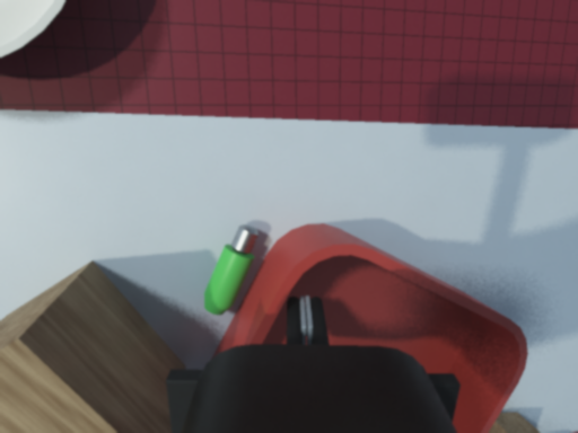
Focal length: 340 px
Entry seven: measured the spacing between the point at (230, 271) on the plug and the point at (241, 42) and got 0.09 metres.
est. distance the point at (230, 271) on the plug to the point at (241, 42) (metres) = 0.09
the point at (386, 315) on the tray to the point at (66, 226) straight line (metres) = 0.15
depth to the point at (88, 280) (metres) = 0.13
